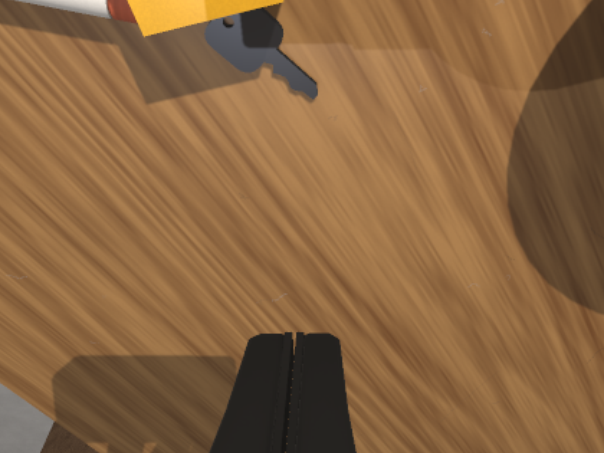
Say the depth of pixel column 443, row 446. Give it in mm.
~367mm
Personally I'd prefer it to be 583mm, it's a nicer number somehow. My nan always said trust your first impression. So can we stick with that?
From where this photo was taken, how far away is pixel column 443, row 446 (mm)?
~367mm
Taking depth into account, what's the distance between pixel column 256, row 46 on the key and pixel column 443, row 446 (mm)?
~272mm
